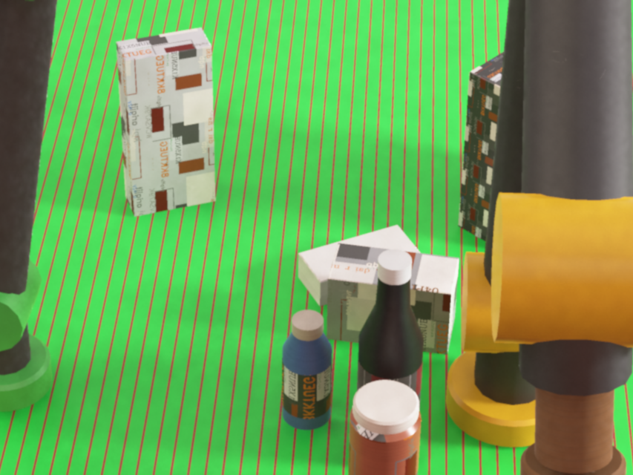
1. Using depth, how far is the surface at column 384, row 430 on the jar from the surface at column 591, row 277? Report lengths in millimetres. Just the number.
558
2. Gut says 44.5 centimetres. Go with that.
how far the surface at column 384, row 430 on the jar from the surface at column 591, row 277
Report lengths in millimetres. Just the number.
558
